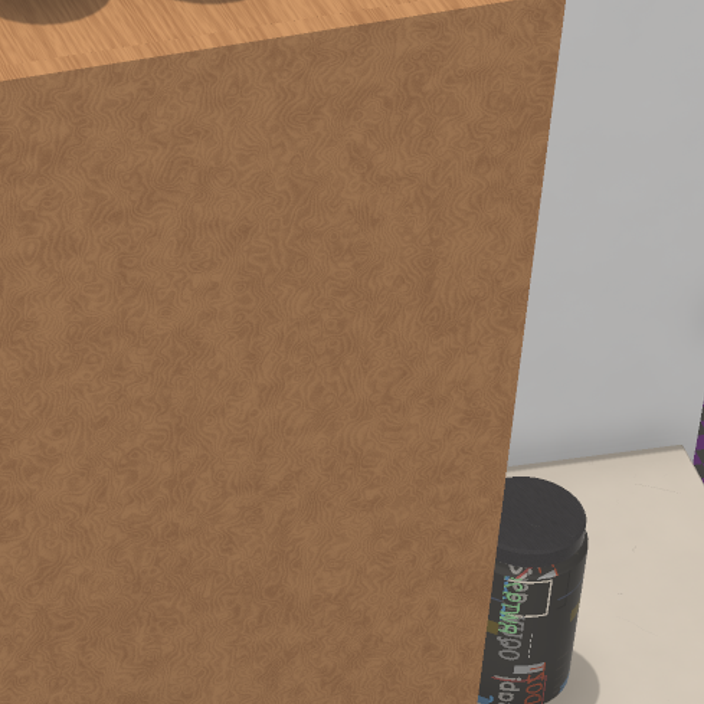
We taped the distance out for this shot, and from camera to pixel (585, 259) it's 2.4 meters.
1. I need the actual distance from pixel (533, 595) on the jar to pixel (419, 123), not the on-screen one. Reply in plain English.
0.5 meters
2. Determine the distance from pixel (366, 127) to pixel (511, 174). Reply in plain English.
It comes to 0.1 meters.
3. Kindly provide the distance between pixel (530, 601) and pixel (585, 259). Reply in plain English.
0.3 meters
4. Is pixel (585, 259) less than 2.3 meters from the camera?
no
